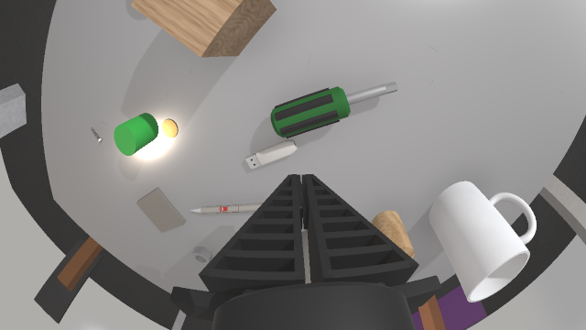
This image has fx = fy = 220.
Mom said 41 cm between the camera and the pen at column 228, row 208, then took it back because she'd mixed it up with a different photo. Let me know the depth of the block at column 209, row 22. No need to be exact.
9 cm.
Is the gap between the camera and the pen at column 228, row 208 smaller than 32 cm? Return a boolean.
True
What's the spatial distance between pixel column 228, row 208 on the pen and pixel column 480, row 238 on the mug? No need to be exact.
25 cm.
